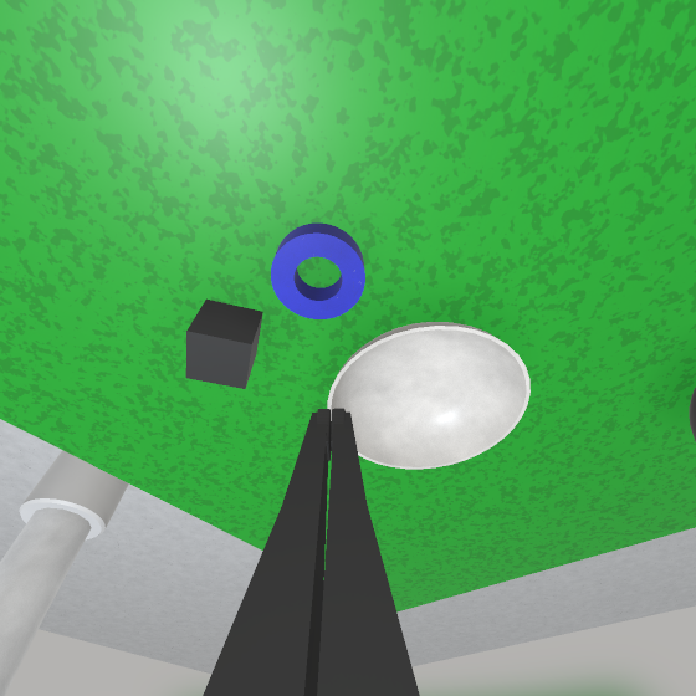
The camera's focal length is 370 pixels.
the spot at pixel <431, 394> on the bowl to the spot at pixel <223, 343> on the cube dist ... 184mm
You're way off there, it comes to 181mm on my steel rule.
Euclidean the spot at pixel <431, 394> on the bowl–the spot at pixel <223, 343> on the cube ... 181mm
